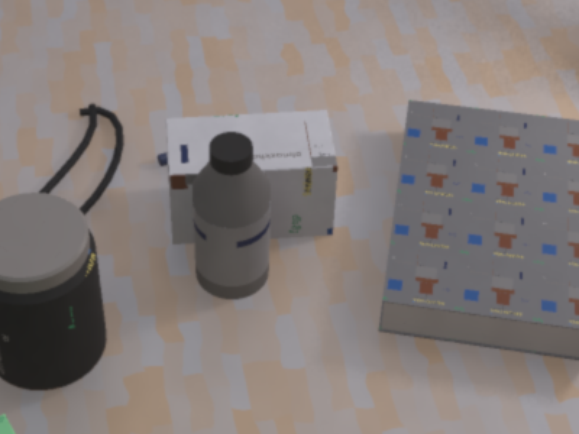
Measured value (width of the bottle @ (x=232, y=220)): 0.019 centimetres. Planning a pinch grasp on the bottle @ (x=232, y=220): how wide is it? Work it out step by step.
0.019 centimetres can't be right, so I'll go by the picture.
Depth ≈ 86.5 cm
Edge pixels: (193, 215), (269, 215)
Apparent size = 269 − 193 = 76 px
Focal length ≈ 1230 px
Physical size = depth × apparent size / focal length = 86.5 × 76 / 1230 = 5.3 cm
